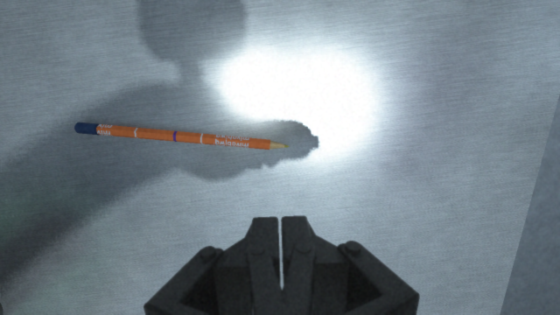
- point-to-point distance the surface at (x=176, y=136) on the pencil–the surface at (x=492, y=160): 0.24 m.
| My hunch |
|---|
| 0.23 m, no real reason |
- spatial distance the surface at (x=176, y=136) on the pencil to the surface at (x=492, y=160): 0.24 m.
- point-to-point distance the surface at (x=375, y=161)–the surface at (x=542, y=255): 1.99 m.
